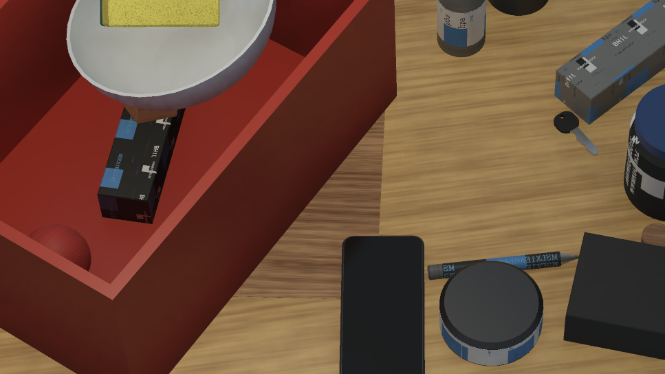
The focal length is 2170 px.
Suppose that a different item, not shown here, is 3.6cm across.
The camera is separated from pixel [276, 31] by 196cm.
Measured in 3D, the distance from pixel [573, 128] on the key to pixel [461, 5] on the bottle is 15cm.
